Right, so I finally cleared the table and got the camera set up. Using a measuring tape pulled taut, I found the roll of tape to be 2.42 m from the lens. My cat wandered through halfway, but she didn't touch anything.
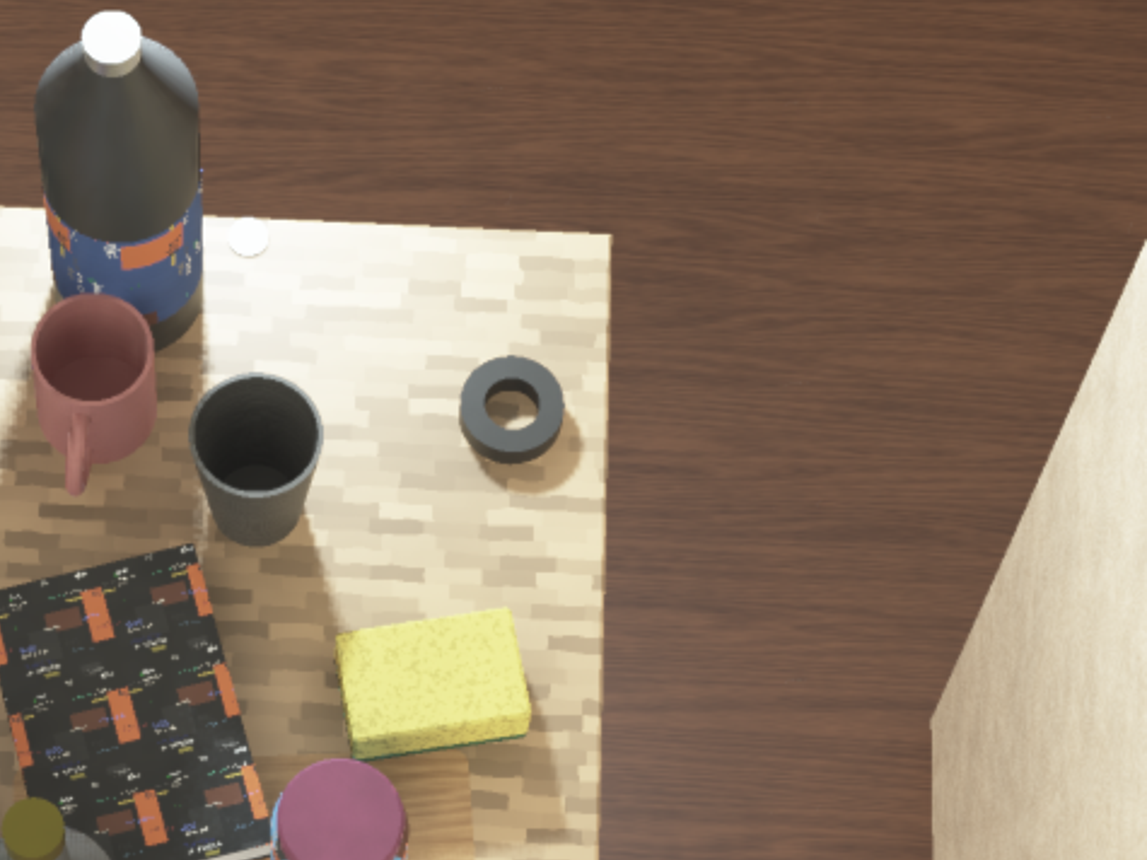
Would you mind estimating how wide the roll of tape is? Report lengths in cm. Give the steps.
Depth ≈ 242.0 cm (from the question)
Edge pixels: (460, 409), (563, 409)
Size in pixels = 563 - 460 = 103 px
Focal length ≈ 4240 px
Physical size = depth × size in pixels / focal length = 242.0 × 103 / 4240 = 5.9 cm
